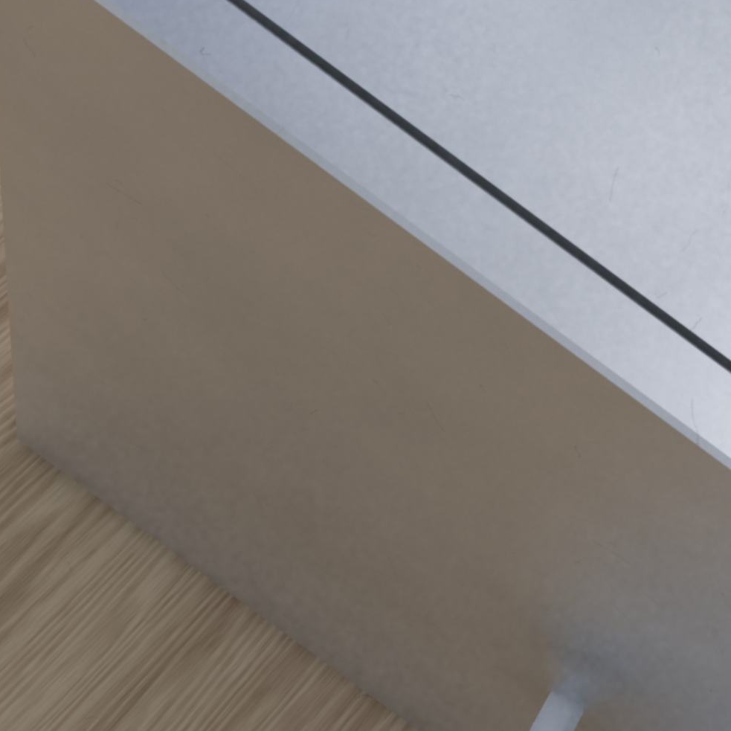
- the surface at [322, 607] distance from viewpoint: 15 inches.
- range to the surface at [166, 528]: 16.4 inches.
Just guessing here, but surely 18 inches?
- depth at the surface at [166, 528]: 16.4 inches.
